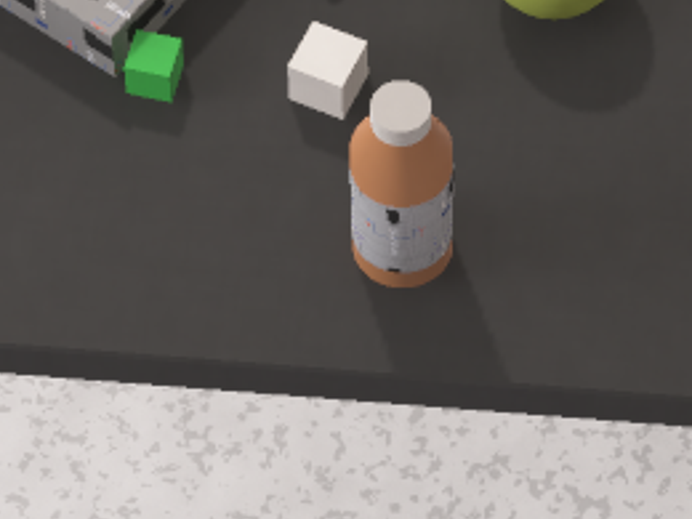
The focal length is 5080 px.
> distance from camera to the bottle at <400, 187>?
Somewhere near 2.51 meters.
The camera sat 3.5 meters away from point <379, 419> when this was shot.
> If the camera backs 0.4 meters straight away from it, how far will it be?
That would be 3.9 meters.
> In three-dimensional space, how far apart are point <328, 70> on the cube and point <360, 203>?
Straight line: 0.11 meters.
